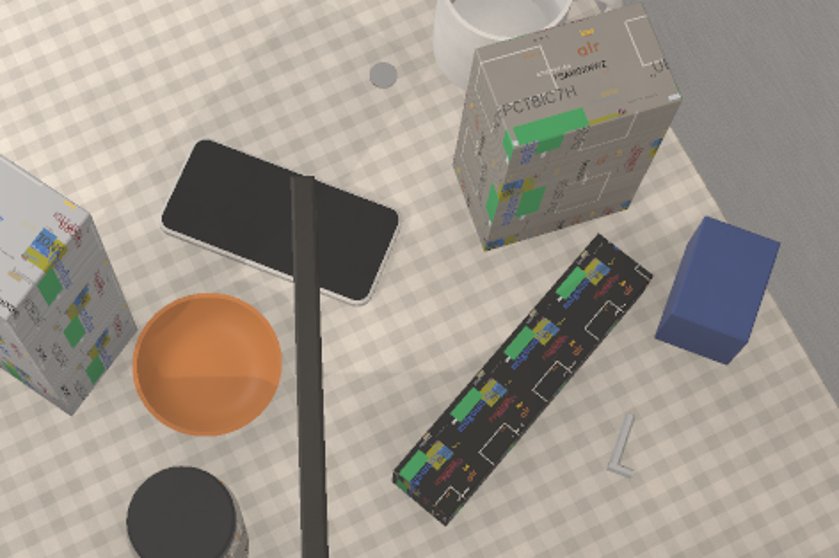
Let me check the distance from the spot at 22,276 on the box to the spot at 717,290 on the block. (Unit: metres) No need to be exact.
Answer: about 0.42 meters
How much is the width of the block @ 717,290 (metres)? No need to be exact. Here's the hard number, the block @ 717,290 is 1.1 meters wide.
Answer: About 0.05 meters, going by the photo. Is 1.1 meters a typo?
